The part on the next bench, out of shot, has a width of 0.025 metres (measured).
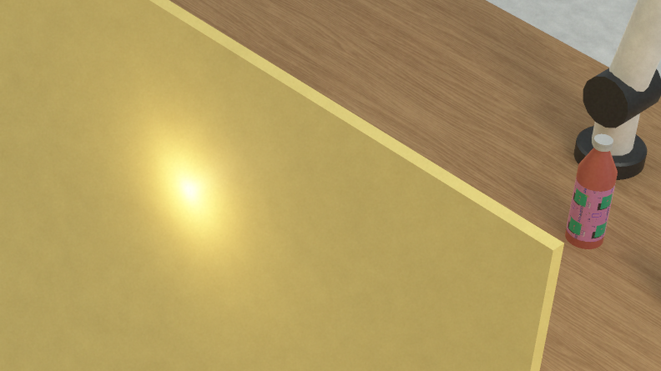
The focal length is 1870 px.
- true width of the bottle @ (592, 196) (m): 0.06
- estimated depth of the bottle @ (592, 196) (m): 2.93
